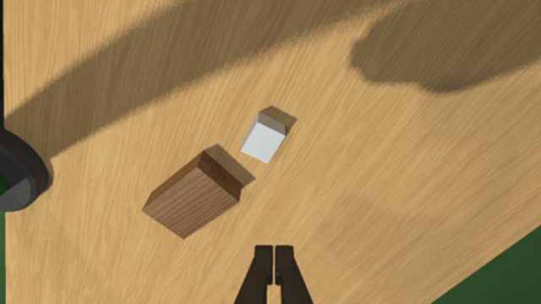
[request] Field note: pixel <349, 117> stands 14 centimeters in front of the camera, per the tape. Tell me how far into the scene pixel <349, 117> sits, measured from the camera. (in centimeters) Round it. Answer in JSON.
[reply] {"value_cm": 14}
